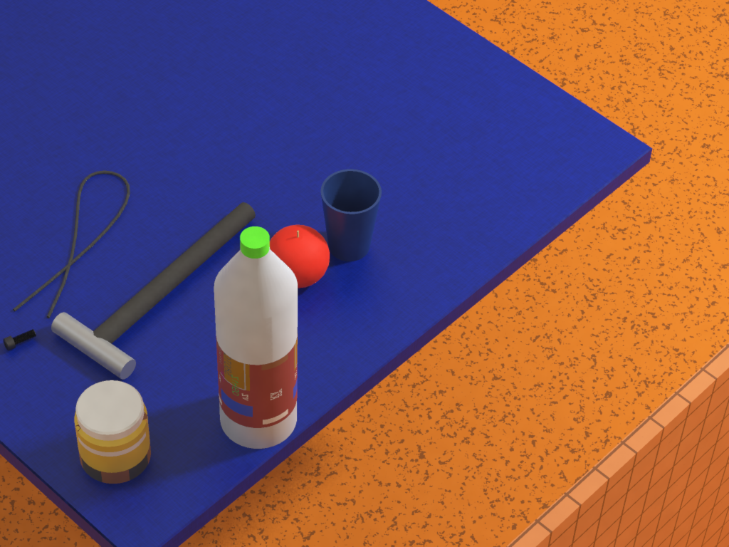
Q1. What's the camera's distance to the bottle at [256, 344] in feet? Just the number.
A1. 6.6

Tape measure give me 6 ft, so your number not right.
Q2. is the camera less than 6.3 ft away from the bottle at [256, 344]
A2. yes

